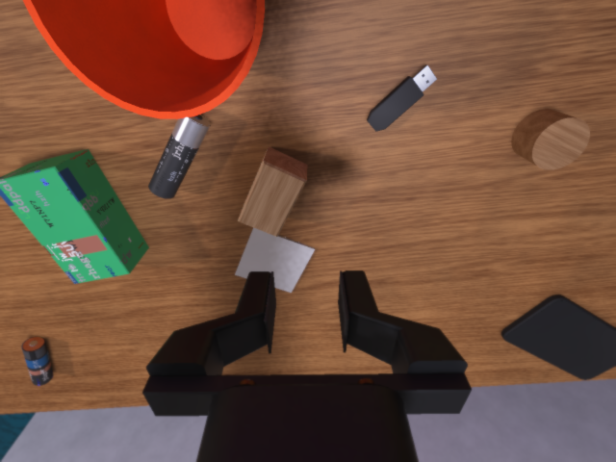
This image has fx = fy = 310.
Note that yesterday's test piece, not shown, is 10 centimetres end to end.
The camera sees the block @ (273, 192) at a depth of 23 centimetres.
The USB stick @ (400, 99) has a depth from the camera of 22 centimetres.
